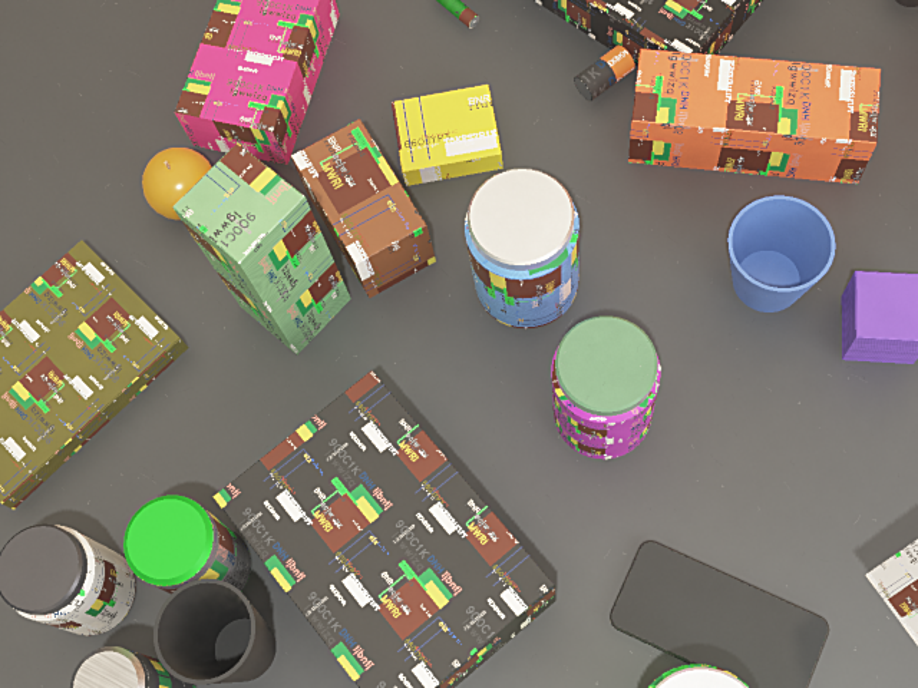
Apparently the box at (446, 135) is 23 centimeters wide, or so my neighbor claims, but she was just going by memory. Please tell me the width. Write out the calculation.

Depth ≈ 109.8 cm
Endpoints: (397, 144), (496, 126)
Apparent span = √((496 - 397)² + (144 - 126)²) = 101 px
Focal length ≈ 1250 px
Real span = depth × apparent span / focal length = 109.8 × 101 / 1250 = 8.9 cm
